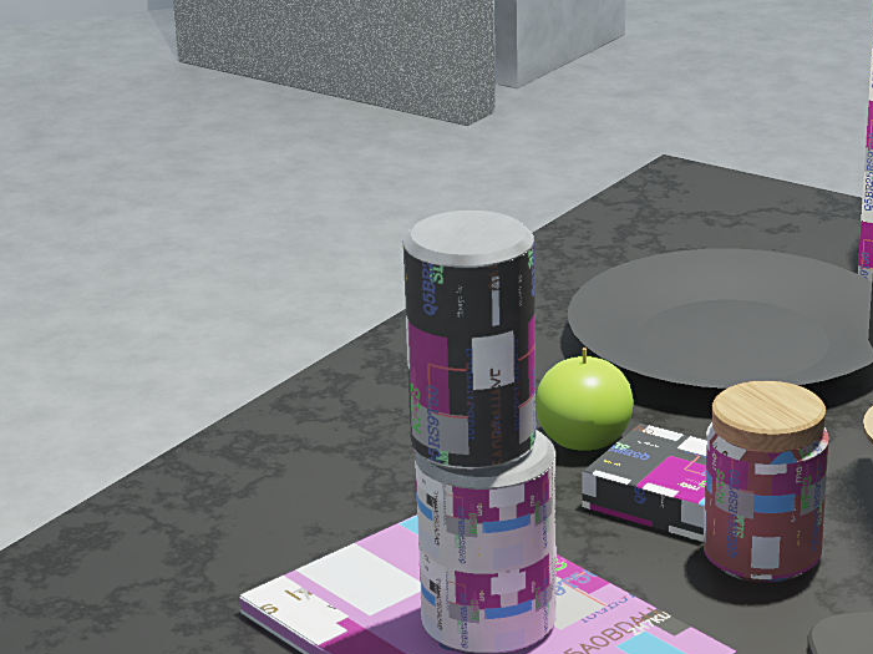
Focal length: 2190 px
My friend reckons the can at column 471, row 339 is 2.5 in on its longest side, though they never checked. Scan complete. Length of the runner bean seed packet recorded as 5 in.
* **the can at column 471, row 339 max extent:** 5.3 in
